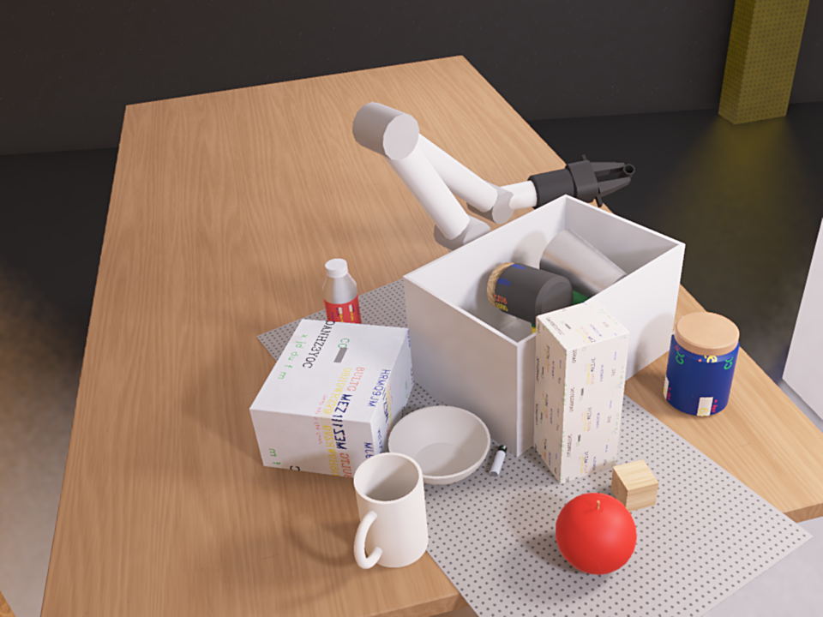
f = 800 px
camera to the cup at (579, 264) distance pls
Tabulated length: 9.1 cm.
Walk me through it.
Physical size = 9.1 cm (as stated)
Opposite edges: (548, 243), (606, 289)
Size in pixels = √((606 - 548)² + (289 - 243)²) = 74 px
Depth = focal length · physical size / size in pixels = 800 · 9.1 / 74 = 98.4 cm
